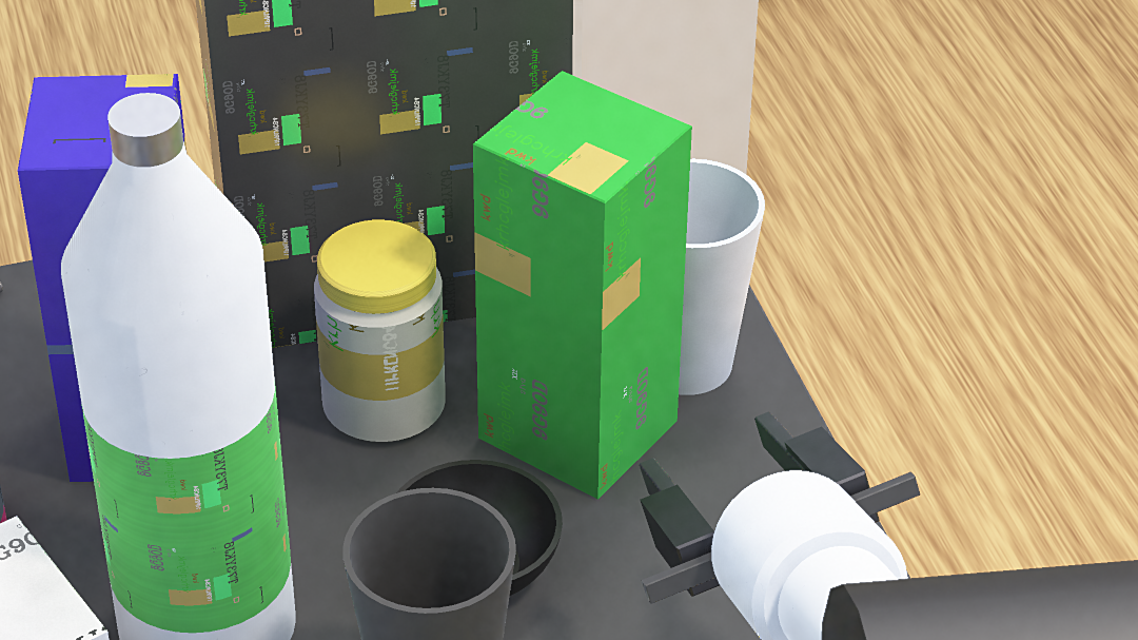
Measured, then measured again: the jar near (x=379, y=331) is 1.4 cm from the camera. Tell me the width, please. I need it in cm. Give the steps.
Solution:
1.4 cm can't be right, so I'll go by the picture.
Distance ≈ 136.3 cm
Endpoints: (317, 332), (443, 328)
Size in the image = sqrt((443 - 317)^2 + (332 - 328)^2) = 126 px
Focal length ≈ 2660 px
True size = distance * size in the image / focal length = 136.3 * 126 / 2660 = 6.5 cm
